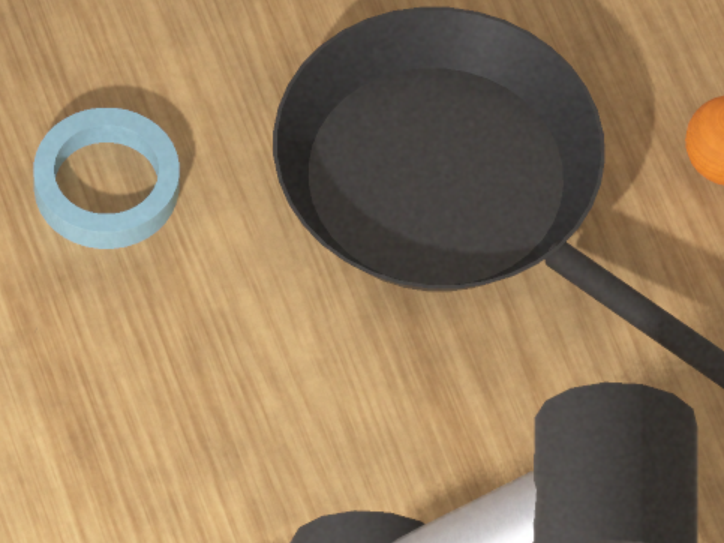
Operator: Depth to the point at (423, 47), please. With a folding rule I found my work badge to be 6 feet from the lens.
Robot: Approximately 12.4 feet.
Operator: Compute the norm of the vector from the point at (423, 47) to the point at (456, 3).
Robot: Looks like 0.2 feet.
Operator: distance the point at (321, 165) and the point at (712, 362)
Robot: Straight line: 1.1 feet.
